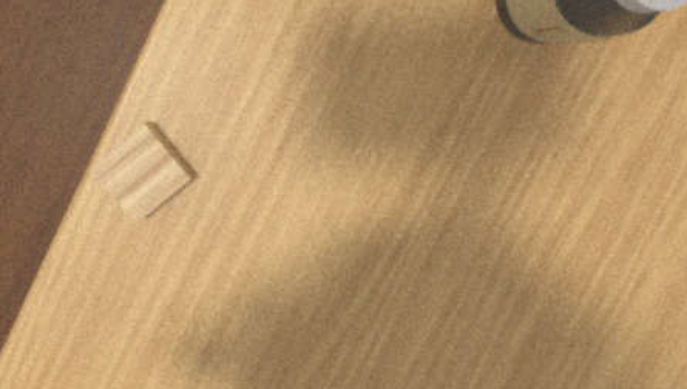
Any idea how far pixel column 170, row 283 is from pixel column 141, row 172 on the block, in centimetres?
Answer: 6.6 cm.
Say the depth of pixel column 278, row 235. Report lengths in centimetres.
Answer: 42.4 cm.
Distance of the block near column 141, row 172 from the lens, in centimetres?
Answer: 37.8 cm.
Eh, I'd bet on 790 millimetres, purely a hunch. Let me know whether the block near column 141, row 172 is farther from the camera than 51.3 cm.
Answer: No.
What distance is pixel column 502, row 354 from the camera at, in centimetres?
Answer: 45 cm.
